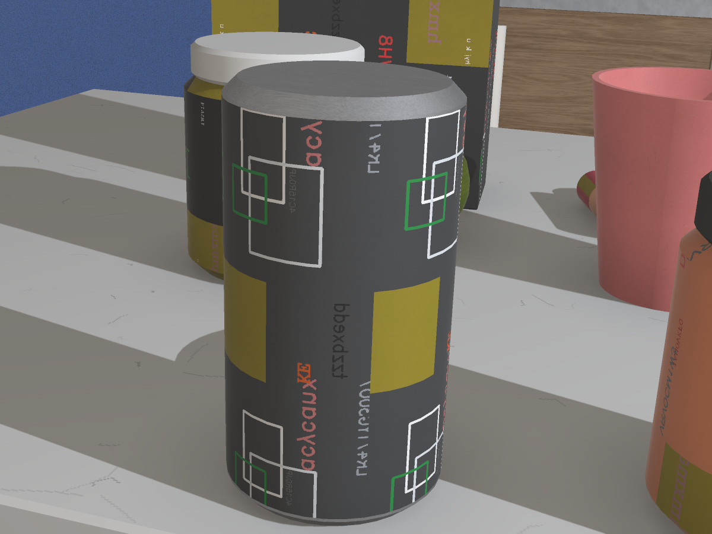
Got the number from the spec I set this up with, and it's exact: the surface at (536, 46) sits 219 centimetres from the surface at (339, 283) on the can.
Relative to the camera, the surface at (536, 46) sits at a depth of 243 centimetres.
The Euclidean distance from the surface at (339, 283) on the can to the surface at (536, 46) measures 219 centimetres.
